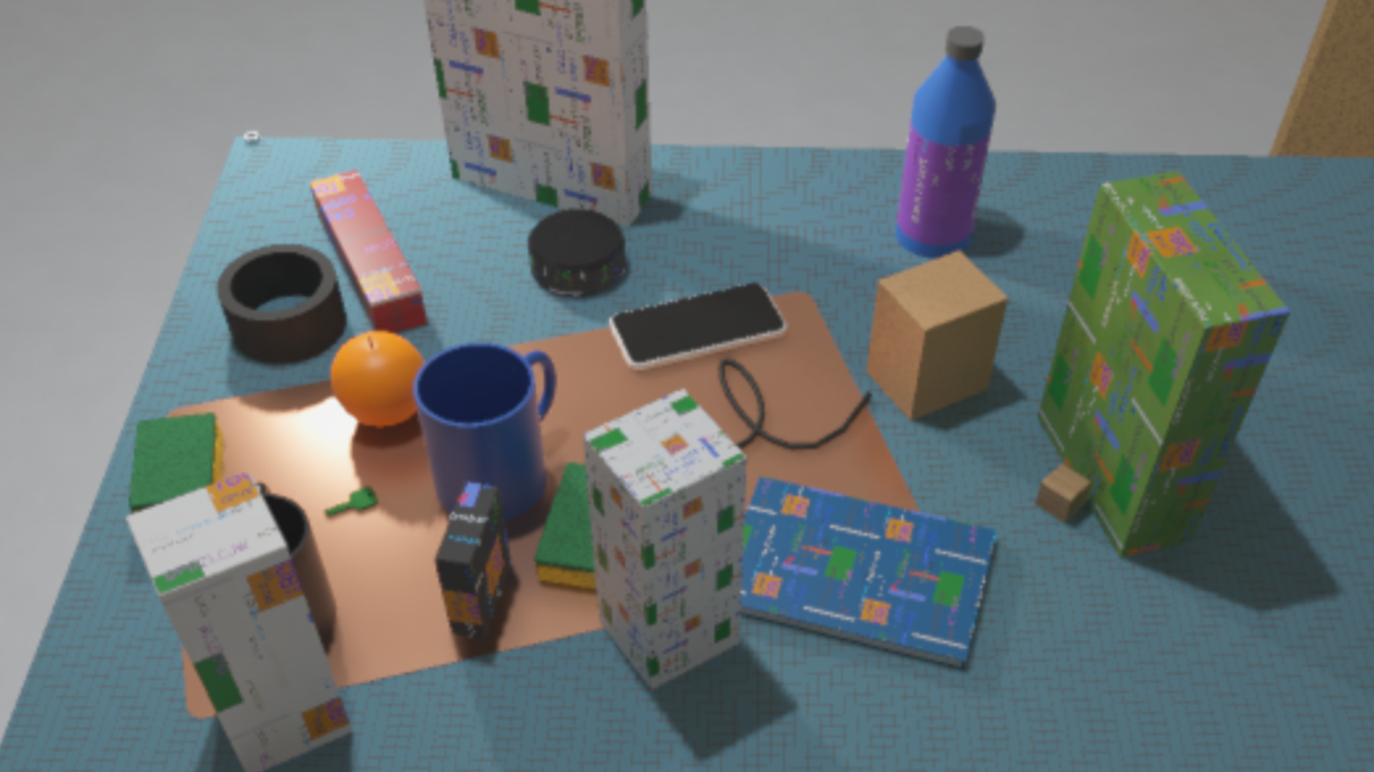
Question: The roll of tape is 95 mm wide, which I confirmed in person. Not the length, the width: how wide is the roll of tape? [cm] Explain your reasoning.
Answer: Physical span = 9.5 cm (given)
Answer: 9.5 cm
